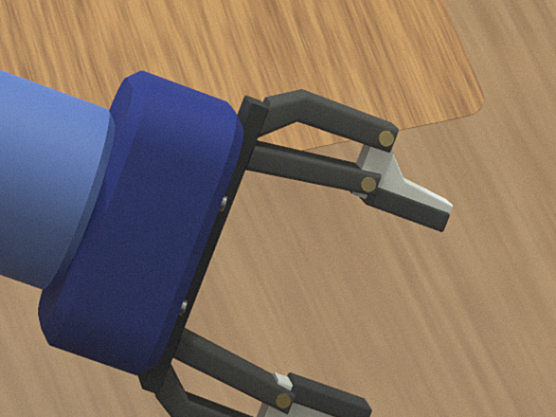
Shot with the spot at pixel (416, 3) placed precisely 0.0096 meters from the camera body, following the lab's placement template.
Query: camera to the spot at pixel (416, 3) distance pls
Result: I think there's been a mix-up: it looks like 1.14 meters, not 0.0096 meters.
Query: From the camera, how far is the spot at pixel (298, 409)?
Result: Around 0.846 meters.
